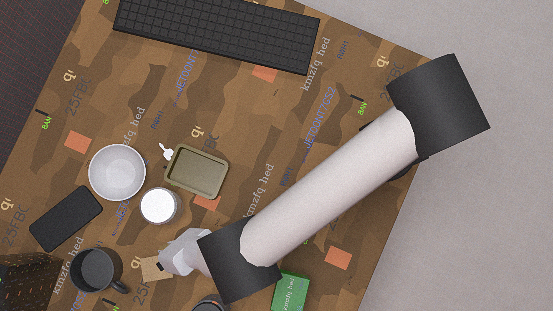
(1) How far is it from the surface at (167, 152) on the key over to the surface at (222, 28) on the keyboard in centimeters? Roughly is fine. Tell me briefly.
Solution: It's about 29 cm.
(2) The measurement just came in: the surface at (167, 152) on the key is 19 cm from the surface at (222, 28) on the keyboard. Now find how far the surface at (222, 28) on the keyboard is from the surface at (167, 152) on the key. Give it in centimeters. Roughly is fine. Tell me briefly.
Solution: Using the given value, 19 cm.
